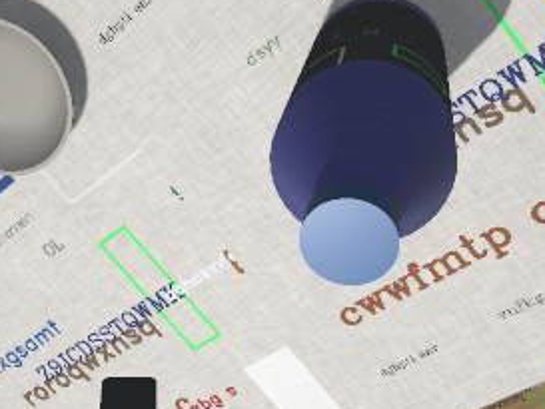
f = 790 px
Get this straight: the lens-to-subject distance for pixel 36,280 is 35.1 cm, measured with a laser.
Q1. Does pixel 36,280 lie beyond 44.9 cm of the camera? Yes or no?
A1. No.

